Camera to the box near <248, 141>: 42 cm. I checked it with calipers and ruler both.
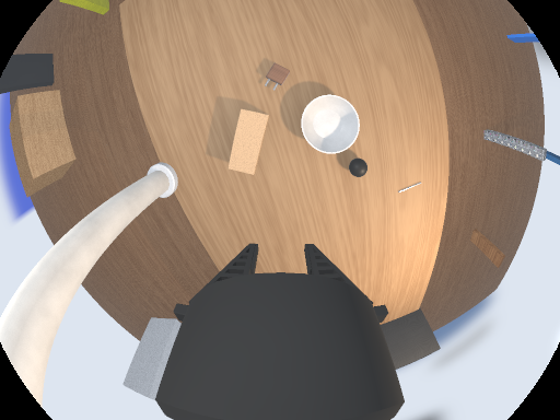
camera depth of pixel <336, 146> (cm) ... 45
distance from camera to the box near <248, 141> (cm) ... 42
